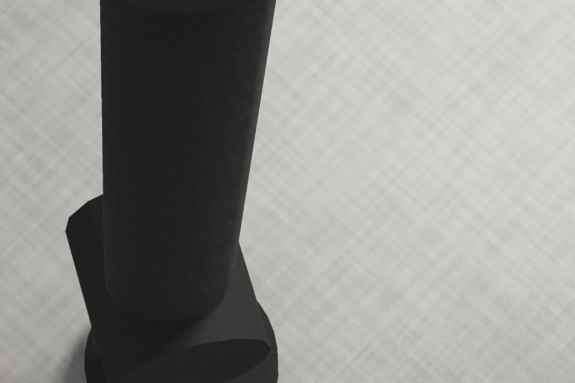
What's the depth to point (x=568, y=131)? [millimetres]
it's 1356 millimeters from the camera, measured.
The stated value is 1356 millimeters.

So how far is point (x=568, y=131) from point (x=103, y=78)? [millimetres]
557 millimeters

